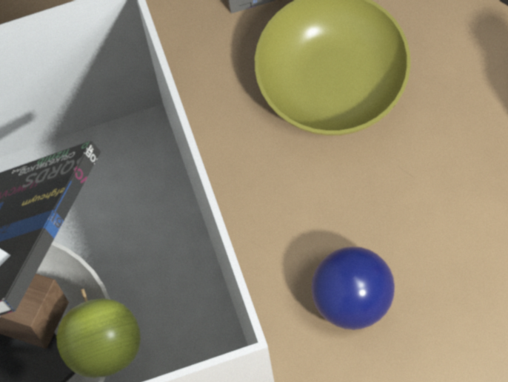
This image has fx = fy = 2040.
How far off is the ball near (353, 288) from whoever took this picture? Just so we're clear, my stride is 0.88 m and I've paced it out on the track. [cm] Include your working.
Actual span ≈ 6.5 cm
Endpoints: (323, 259), (382, 317)
Span in pixels = sqrt((382 - 323)^2 + (317 - 259)^2) = 83 px
Depth = focal length * actual span / span in pixels = 2040 * 6.5 / 83 = 159.8 cm
